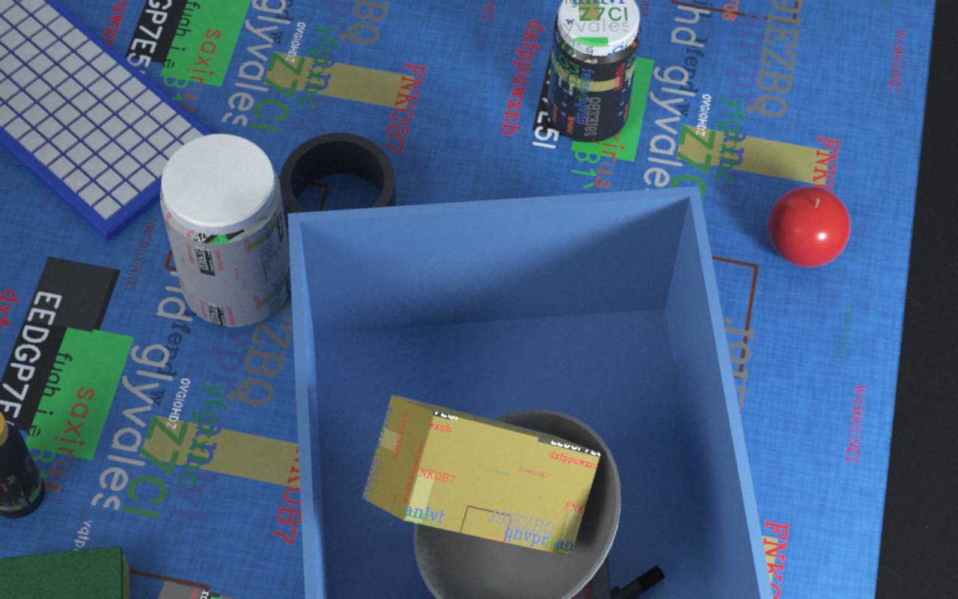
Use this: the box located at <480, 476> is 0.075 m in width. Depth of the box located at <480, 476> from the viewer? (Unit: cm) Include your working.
Actual span = 7.5 cm (given)
Opposite edges: (466, 533), (495, 421)
Apparent span = √((495 − 466)² + (533 − 421)²) = 116 px
Focal length ≈ 1800 px
Depth = focal length × actual span ÷ apparent span = 1800 × 7.5 ÷ 116 = 116.4 cm
